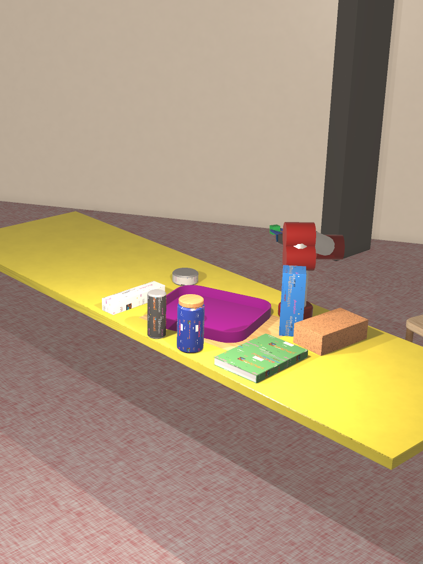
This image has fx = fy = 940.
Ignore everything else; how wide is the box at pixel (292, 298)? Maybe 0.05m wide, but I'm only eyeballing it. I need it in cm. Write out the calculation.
Distance from the camera ≈ 265.1 cm
Edges: (280, 300), (304, 301)
Span in pixels = √((304 - 280)² + (301 - 300)²) = 24 px
Actual span = distance from the camera · span in pixels / focal length = 265.1 · 24 / 940 = 6.8 cm
